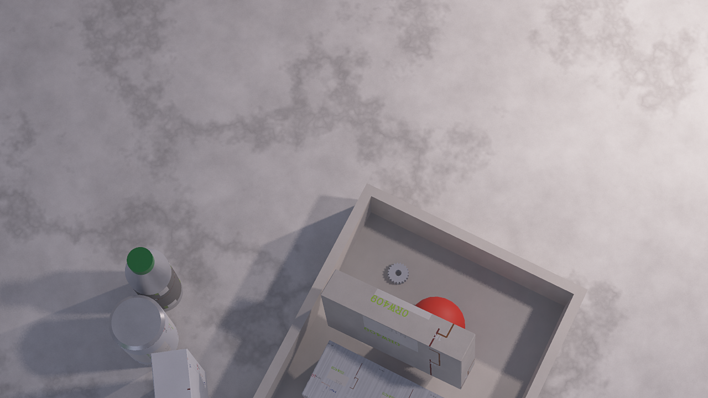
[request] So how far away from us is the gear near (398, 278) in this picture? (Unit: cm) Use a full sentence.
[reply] The gear near (398, 278) sits 159 centimetres from the camera.
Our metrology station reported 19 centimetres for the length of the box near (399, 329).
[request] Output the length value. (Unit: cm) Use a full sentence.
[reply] The overall length of the box near (399, 329) works out to 19 centimetres.
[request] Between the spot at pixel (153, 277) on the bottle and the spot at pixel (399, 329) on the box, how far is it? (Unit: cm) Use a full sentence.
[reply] A straight line from the spot at pixel (399, 329) on the box to the spot at pixel (153, 277) on the bottle would be 29 centimetres long.
